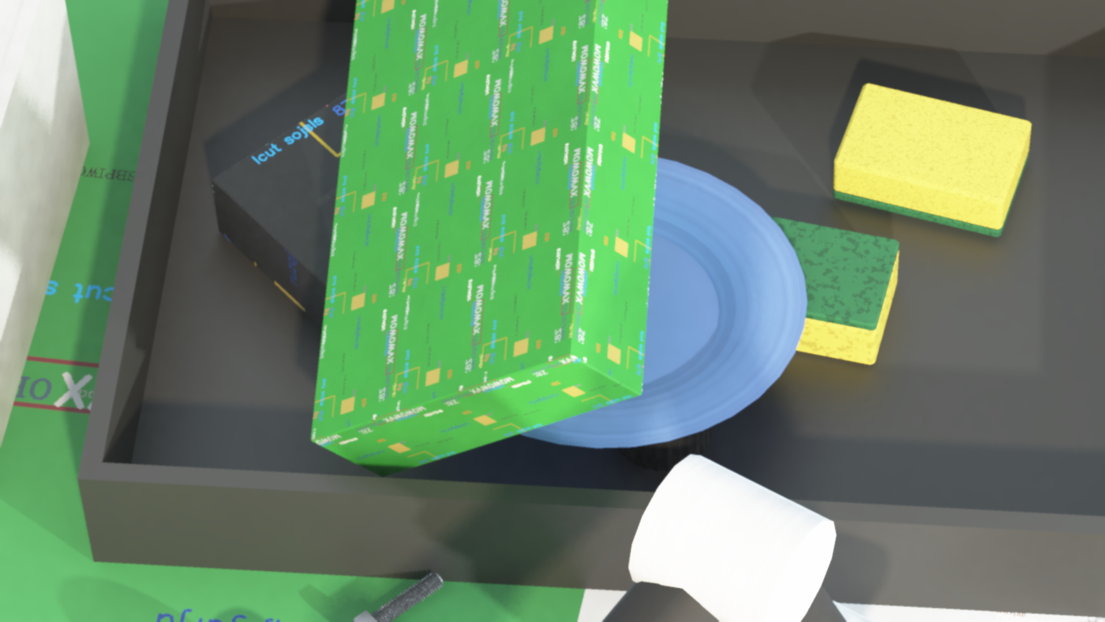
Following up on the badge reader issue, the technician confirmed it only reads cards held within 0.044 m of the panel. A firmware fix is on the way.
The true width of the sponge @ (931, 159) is 0.07 m.
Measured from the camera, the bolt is 2.21 m away.
